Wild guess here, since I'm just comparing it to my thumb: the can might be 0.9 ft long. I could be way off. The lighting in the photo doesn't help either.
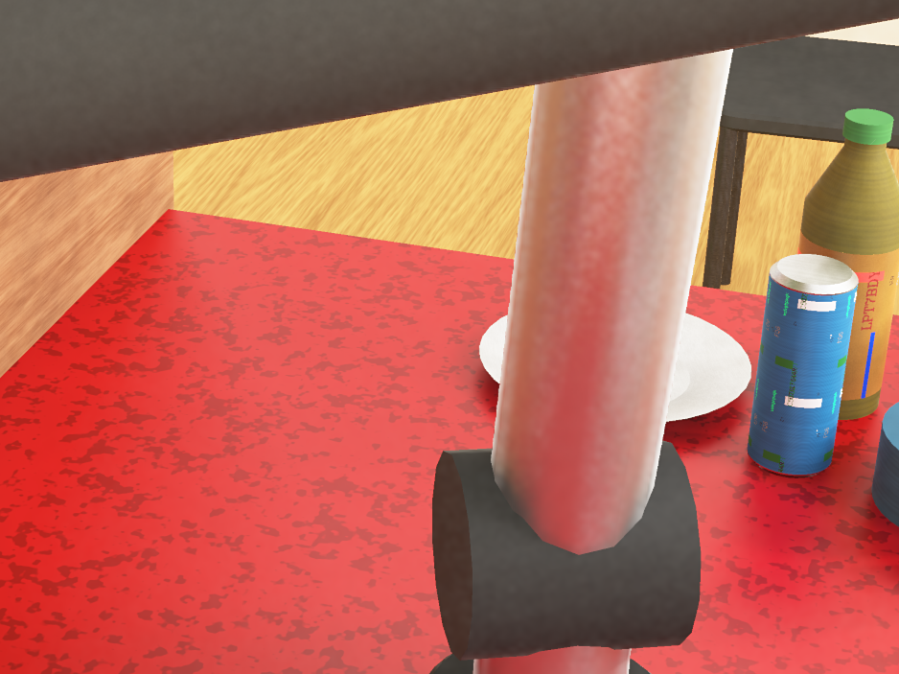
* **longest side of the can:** 0.5 ft
